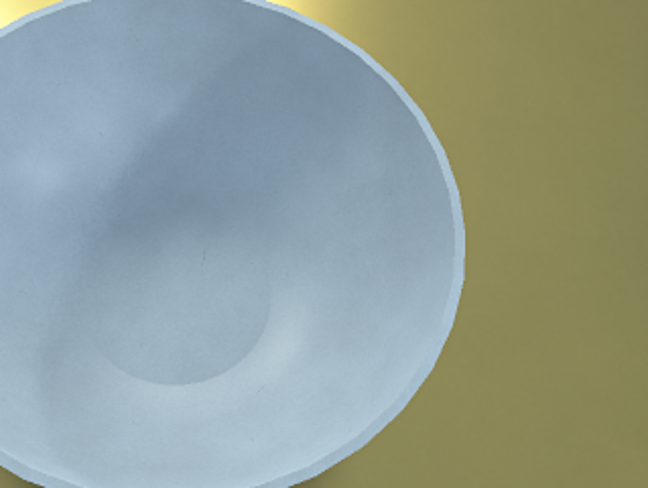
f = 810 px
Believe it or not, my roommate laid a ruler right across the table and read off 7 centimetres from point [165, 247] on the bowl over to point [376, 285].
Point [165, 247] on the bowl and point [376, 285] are 7 centimetres apart.
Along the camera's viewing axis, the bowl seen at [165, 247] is 26 centimetres out.
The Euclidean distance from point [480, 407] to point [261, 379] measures 7 centimetres.
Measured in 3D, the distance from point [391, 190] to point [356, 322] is 4 centimetres.
